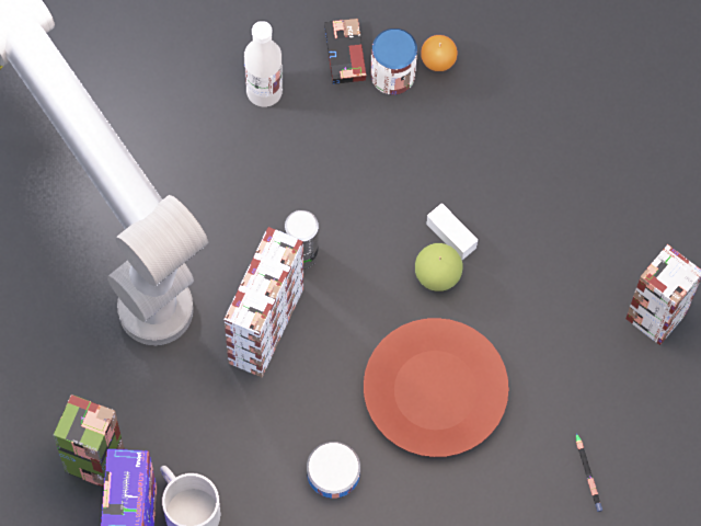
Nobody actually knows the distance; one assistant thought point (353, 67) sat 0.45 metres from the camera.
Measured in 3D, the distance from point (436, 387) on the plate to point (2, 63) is 0.86 metres.
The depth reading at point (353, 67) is 4.26 metres.
